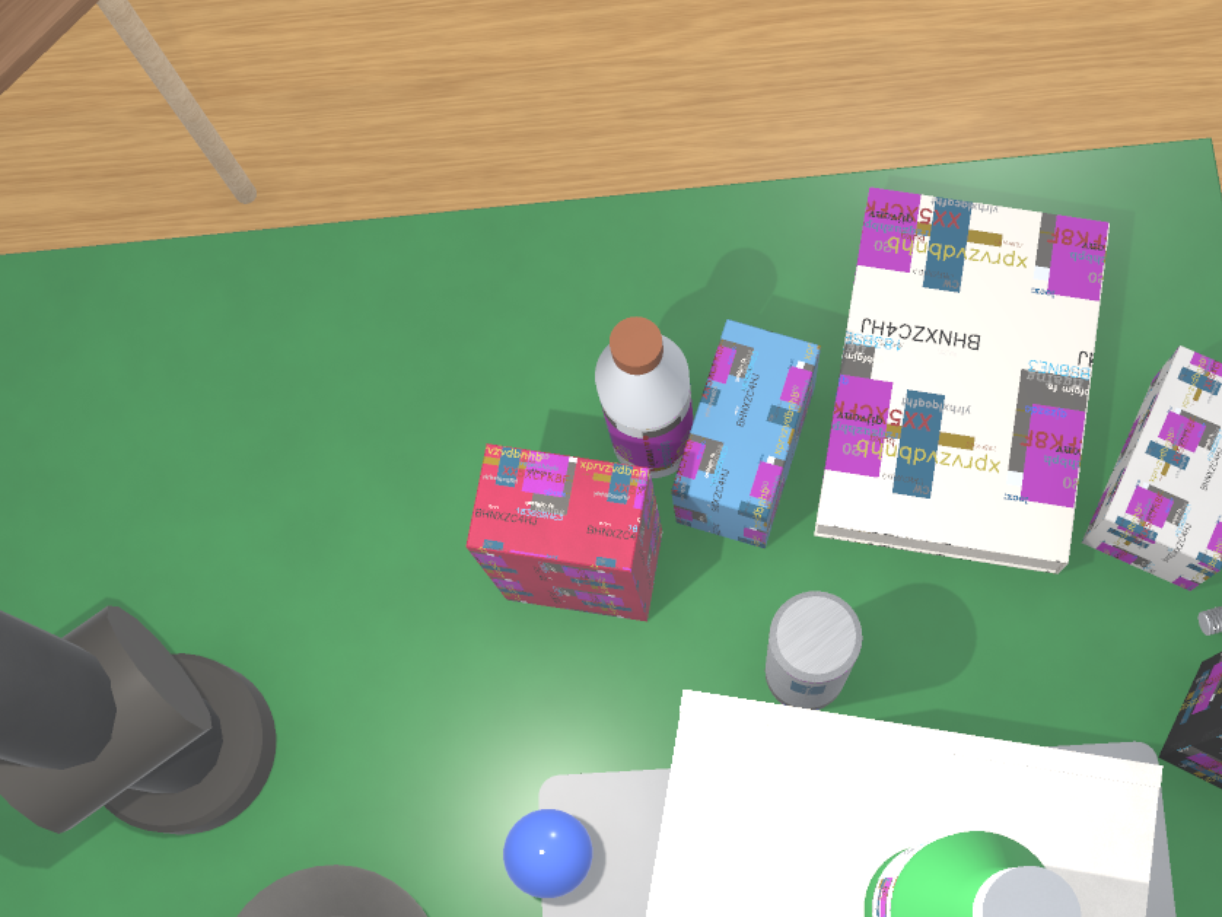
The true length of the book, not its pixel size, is 24.5 cm.
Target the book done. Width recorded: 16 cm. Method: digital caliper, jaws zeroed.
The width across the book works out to 16 cm.
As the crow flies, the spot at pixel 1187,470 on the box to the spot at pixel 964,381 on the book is 15.1 cm.
